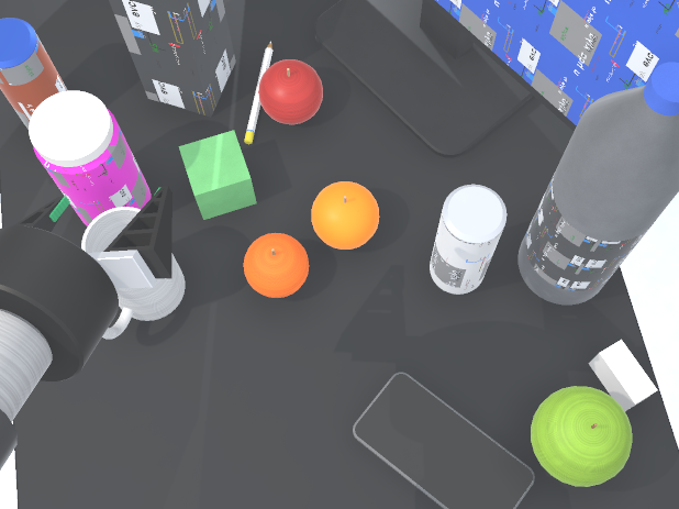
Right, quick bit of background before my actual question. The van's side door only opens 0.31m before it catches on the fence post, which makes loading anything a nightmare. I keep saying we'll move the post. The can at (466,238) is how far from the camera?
0.703m
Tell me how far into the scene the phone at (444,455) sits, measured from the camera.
0.76m
